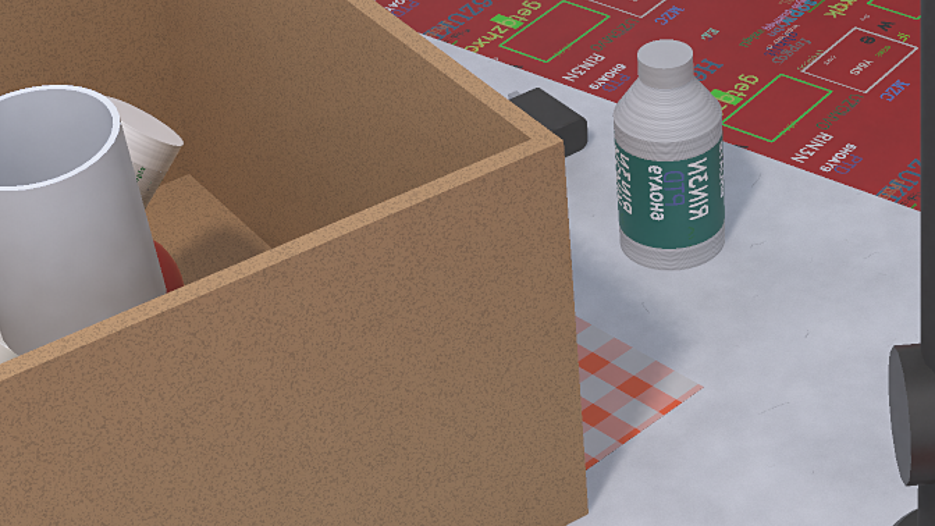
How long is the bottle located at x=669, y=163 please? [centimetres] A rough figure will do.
Along its longest axis, the bottle located at x=669, y=163 measures 13 cm.
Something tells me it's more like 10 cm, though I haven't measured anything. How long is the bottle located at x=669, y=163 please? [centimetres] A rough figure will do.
The true length of the bottle located at x=669, y=163, not its pixel size, is 13 cm.
